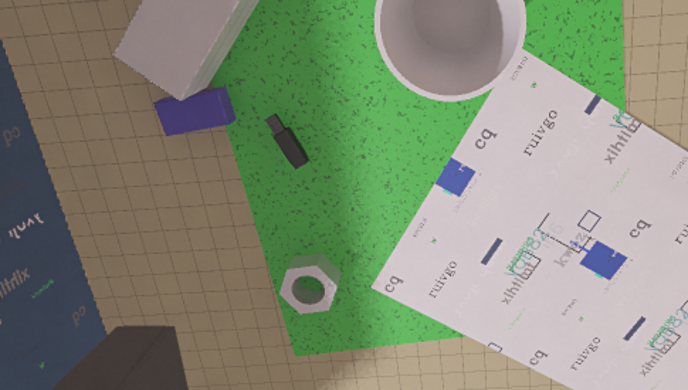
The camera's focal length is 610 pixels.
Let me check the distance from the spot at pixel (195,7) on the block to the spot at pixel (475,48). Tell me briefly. Close to 167 mm.
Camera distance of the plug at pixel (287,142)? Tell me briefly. About 431 mm from the camera.
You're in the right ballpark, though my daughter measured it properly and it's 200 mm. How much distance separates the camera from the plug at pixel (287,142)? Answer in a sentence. The depth is 200 mm.
